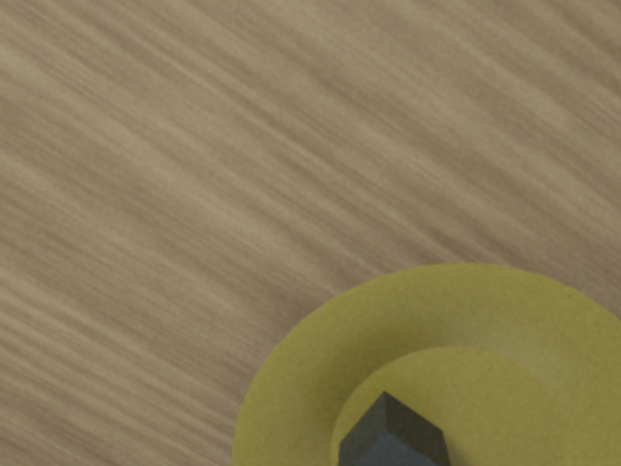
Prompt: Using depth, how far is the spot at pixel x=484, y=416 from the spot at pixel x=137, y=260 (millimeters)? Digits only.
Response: 141

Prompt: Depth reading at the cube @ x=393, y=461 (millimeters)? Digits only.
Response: 185

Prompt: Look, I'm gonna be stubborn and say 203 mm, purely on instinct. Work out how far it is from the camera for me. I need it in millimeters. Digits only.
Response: 185

